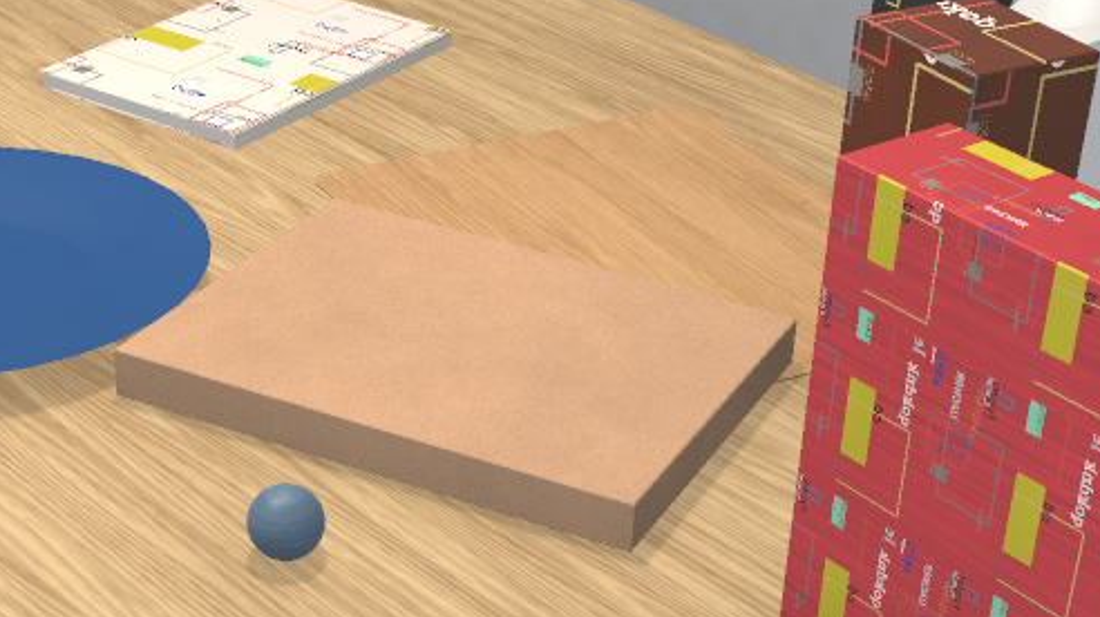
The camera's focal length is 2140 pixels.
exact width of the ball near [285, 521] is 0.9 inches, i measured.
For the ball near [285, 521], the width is 0.9 inches.
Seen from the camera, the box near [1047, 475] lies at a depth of 21.4 inches.
